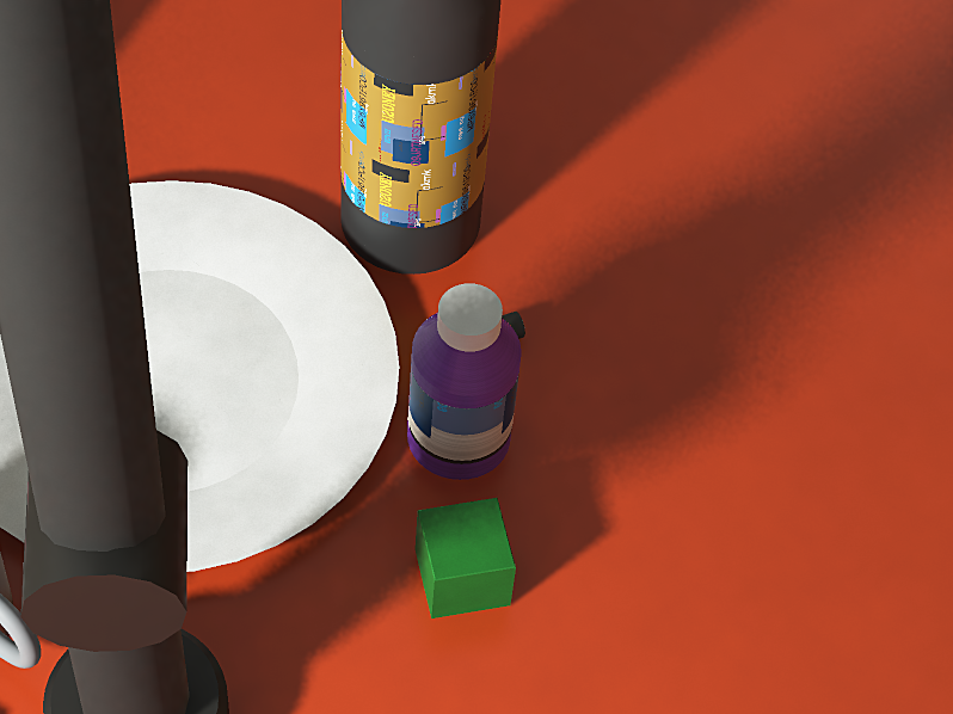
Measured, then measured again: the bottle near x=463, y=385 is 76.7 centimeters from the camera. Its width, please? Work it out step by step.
Depth = 76.7 cm, as given
Edge pixels: (411, 376), (516, 386)
Span in pixels = √((516 - 411)² + (386 - 376)²) = 105 px
Focal length ≈ 2170 px
Physical span = depth · span in pixels / focal length = 76.7 · 105 / 2170 = 3.7 cm
